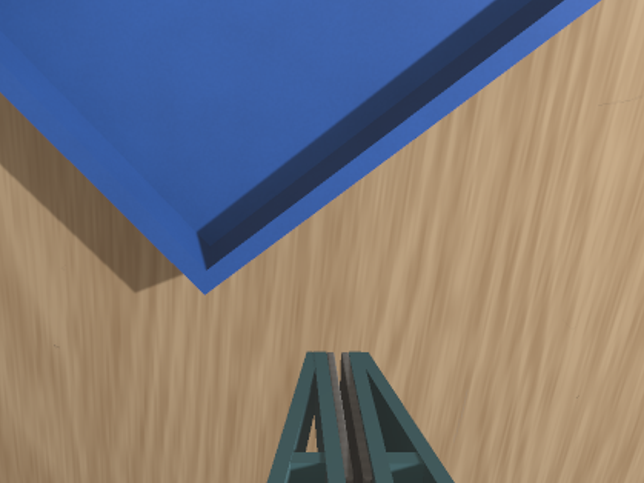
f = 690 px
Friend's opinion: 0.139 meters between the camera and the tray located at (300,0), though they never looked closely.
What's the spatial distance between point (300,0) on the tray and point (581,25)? 0.071 meters
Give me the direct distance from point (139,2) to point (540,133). 0.109 meters
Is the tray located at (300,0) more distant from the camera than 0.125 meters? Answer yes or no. yes
